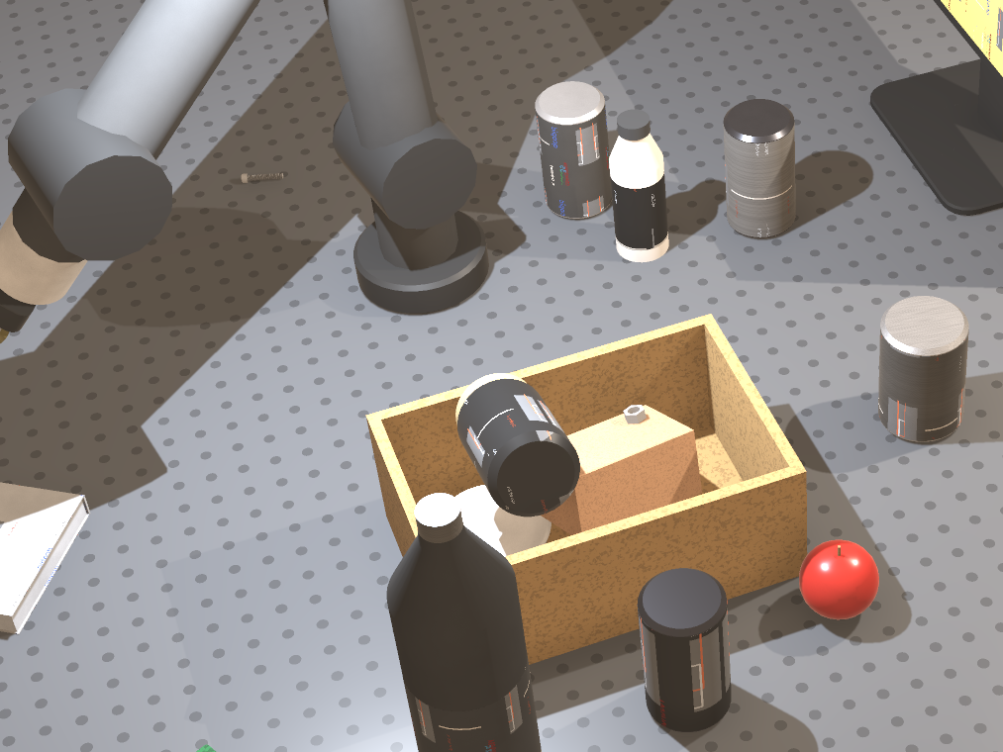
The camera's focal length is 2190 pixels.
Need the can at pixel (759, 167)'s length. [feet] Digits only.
0.4
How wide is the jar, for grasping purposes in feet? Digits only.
0.2
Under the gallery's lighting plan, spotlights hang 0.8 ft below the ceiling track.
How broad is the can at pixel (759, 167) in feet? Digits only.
0.2
